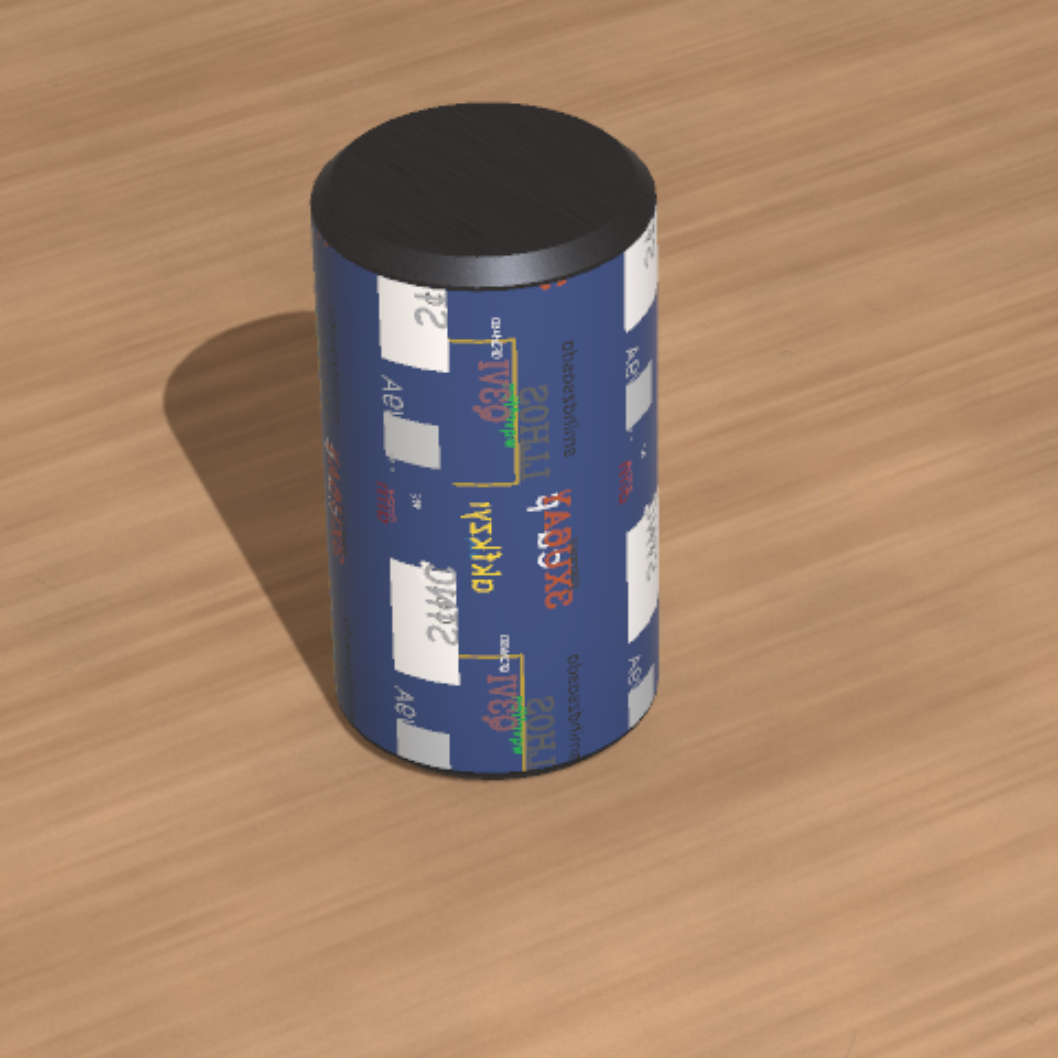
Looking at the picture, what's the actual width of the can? 6.5 cm
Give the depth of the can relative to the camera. 93 cm
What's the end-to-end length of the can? 13.4 cm
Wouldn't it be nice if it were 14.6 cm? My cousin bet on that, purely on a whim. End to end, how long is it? 13.4 cm
